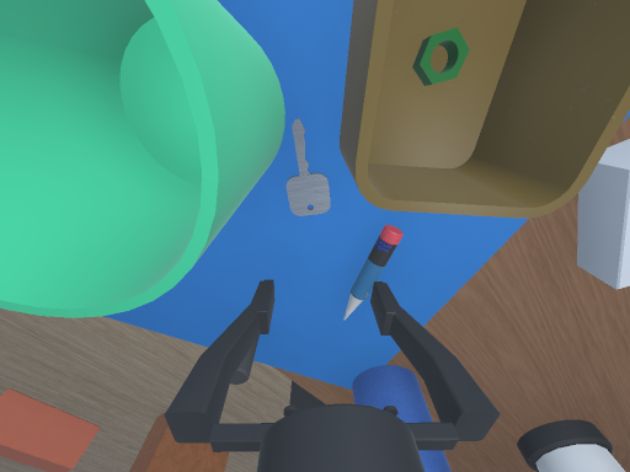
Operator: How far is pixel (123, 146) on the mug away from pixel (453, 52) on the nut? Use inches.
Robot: 6.6 inches
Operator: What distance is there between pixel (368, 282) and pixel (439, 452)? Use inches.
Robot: 5.6 inches
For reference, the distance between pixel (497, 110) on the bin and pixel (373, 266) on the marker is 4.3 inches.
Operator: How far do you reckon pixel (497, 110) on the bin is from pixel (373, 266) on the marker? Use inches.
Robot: 4.3 inches
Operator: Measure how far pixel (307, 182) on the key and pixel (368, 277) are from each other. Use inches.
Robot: 3.1 inches
